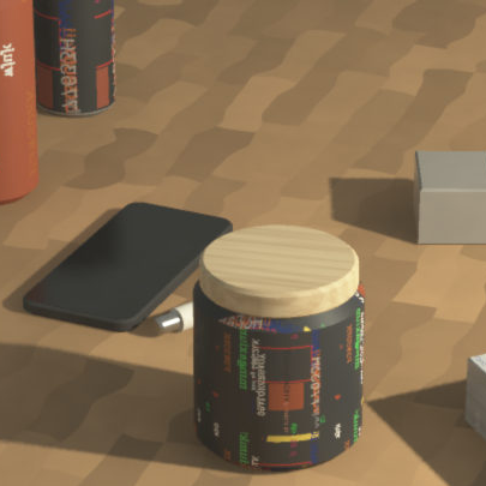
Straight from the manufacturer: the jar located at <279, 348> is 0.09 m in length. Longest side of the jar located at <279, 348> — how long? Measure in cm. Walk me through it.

Actual size = 9.0 cm (as stated)
No estimate is needed, so the answer is 9.0 cm.
